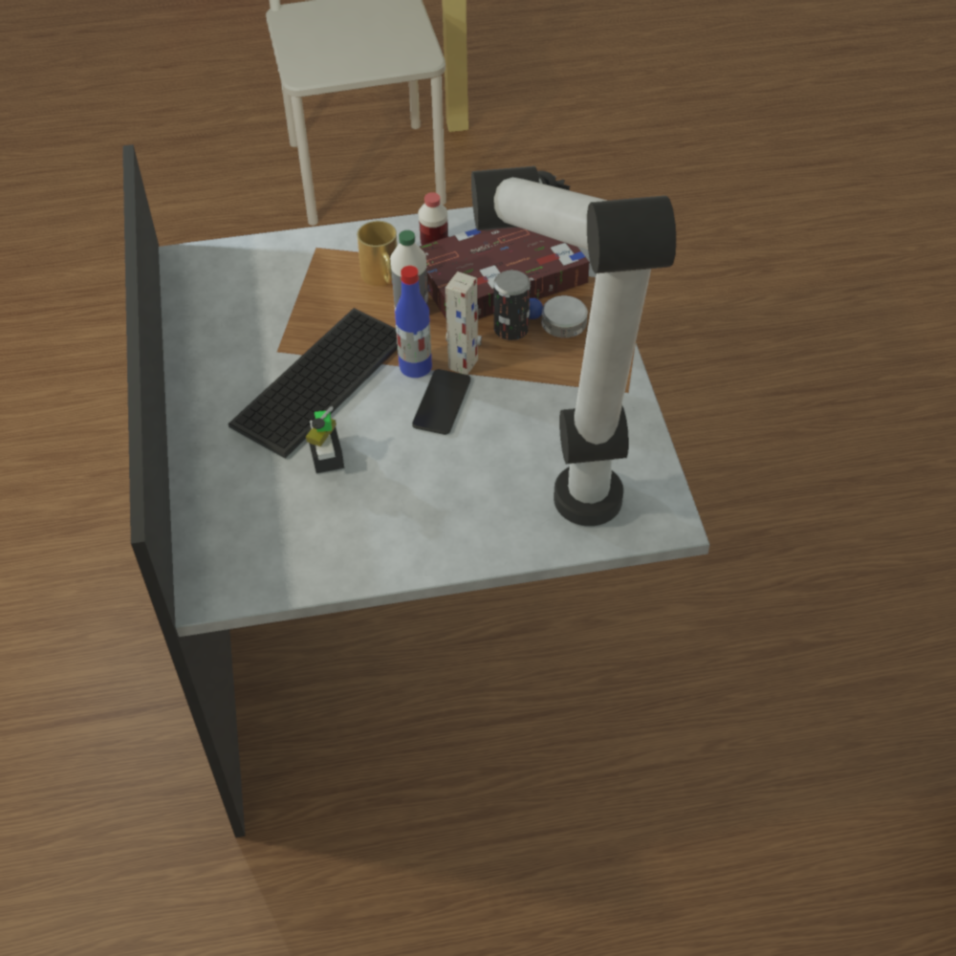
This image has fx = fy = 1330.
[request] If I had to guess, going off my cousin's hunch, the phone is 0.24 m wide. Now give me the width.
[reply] Around 0.07 m, I'd say.
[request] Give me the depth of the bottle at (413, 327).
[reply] 2.32 m, roughly.
